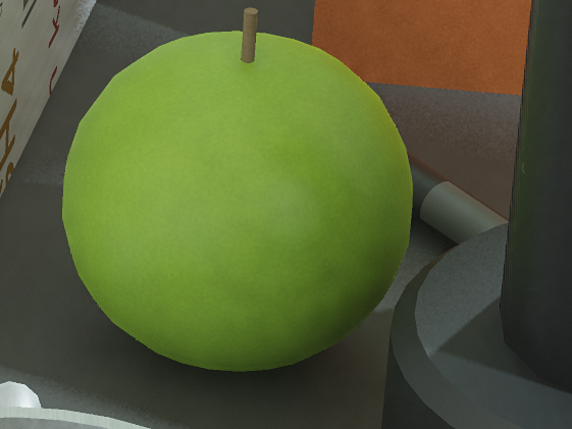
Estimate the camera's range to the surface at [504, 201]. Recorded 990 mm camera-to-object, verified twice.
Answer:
990 mm
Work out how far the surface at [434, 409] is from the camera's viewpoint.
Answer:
866 mm
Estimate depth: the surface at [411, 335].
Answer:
881 mm
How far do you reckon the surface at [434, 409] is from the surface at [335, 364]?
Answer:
71 mm
